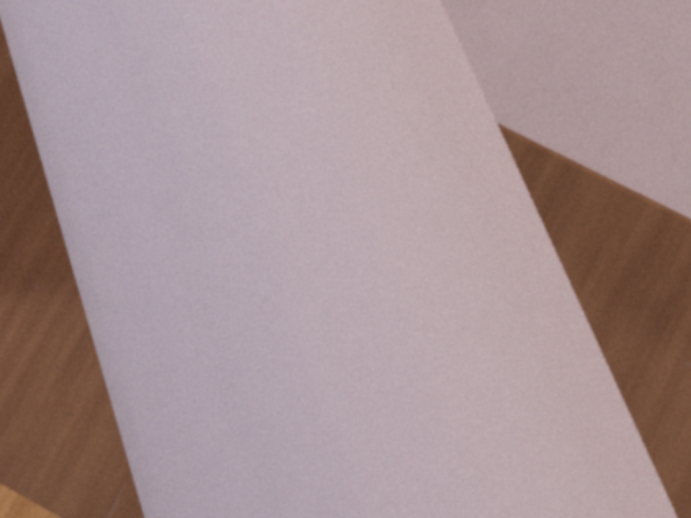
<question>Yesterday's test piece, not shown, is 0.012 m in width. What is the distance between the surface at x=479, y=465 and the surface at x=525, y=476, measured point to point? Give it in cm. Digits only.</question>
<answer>0.7</answer>
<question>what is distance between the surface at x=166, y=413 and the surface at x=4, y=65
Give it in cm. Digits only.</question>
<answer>36.1</answer>
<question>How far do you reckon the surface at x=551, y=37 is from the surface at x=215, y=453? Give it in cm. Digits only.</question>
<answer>126.1</answer>
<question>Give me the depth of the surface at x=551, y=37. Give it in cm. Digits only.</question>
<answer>169.9</answer>
